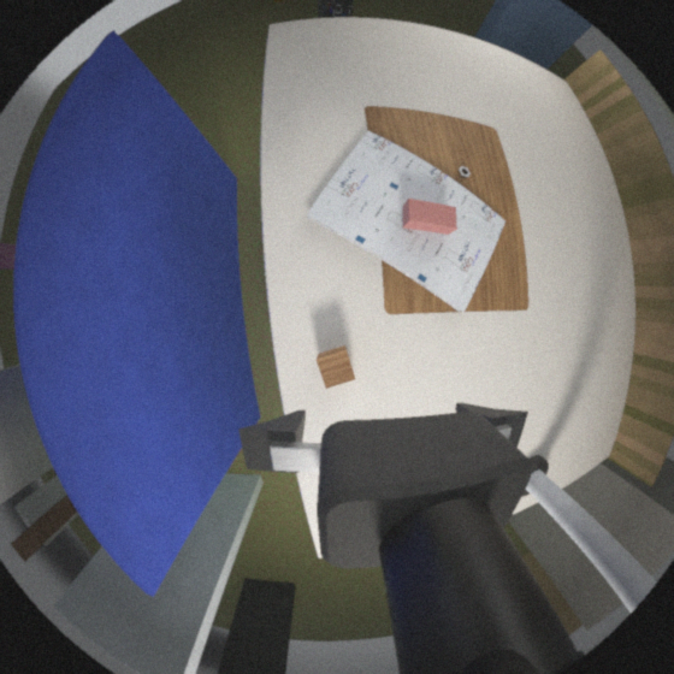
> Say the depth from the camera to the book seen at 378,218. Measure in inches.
10.6 inches.
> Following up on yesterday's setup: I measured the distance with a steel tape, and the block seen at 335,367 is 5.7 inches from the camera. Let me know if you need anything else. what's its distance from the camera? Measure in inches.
5.7 inches.
